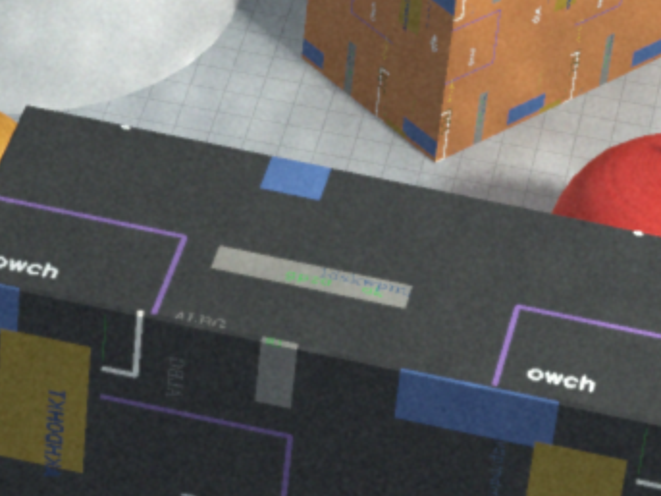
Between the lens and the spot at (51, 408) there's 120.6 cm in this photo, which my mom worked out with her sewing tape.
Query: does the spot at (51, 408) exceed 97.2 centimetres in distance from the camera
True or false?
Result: True.
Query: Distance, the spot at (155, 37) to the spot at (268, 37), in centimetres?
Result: It comes to 7 centimetres.
